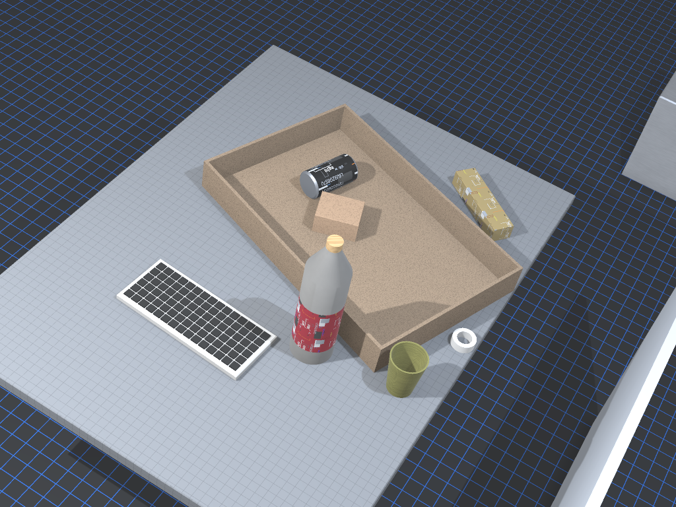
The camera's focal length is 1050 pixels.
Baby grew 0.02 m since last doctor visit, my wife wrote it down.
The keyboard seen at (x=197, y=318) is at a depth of 2.06 m.
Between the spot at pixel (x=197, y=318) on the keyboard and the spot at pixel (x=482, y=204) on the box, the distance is 0.72 m.
